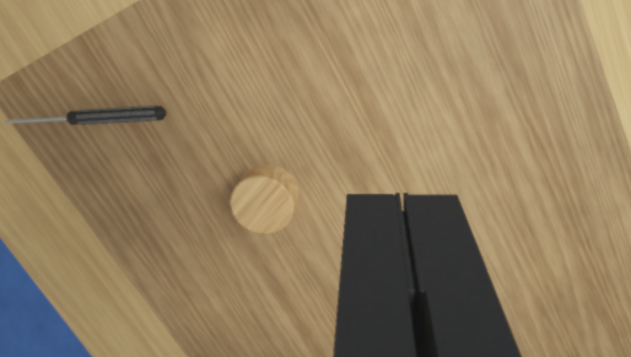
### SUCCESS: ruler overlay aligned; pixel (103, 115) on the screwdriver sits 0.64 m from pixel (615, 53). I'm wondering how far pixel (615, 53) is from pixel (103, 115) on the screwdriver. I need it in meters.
0.64 m.

